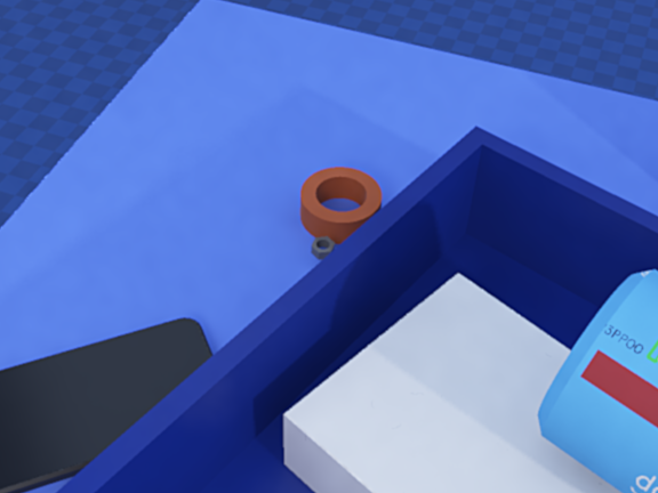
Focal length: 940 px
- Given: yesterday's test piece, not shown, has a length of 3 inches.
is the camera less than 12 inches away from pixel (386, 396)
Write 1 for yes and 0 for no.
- 0
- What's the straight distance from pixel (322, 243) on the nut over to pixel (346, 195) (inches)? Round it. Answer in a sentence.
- Measured in 3D, the distance from pixel (322, 243) on the nut to pixel (346, 195) is 2 inches.
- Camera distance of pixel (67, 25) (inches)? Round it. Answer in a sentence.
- Relative to the camera, pixel (67, 25) sits at a depth of 83 inches.
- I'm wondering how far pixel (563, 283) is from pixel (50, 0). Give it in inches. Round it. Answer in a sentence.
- The straight-line distance between pixel (50, 0) and pixel (563, 283) is 74 inches.
